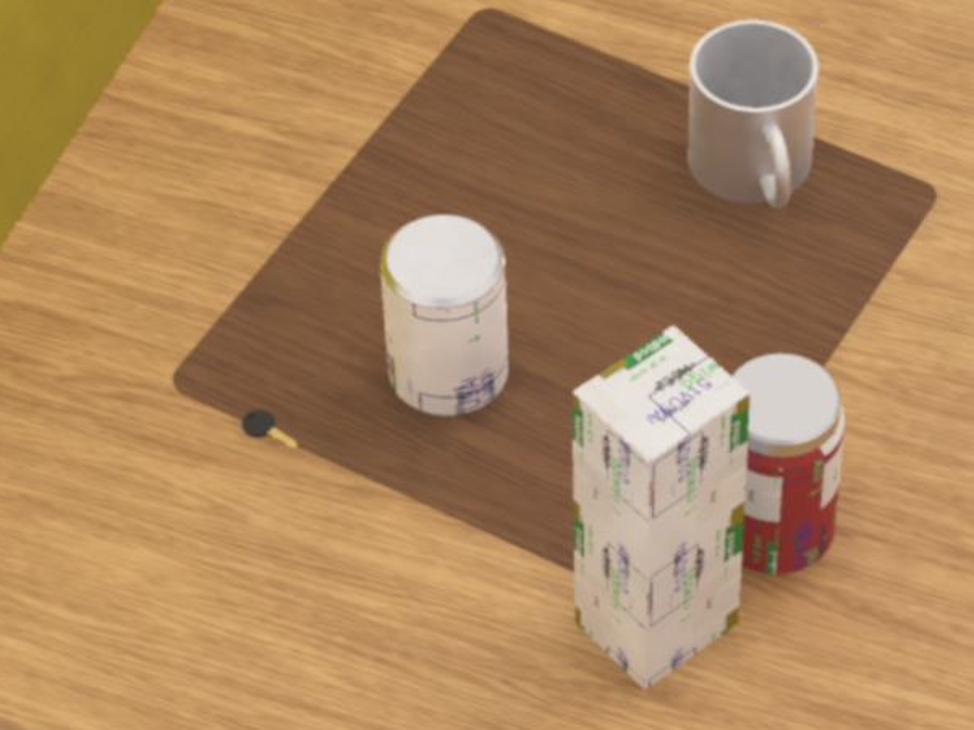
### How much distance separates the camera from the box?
About 1.85 m.

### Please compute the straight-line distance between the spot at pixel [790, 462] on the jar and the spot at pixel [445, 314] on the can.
About 0.23 m.

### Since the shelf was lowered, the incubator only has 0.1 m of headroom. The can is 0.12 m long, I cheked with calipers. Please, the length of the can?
0.12 m.

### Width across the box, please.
About 0.09 m.

